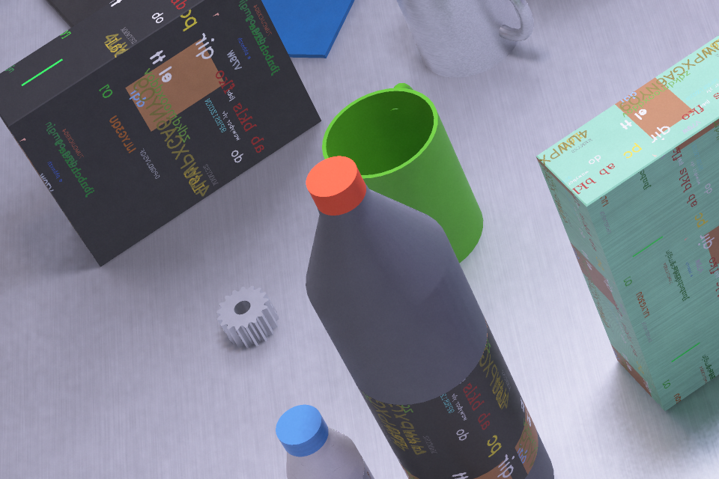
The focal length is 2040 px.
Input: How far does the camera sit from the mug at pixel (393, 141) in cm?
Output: 150
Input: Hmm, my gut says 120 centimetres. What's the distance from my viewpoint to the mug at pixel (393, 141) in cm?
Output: 150
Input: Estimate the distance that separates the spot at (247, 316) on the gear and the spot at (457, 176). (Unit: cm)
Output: 18.6
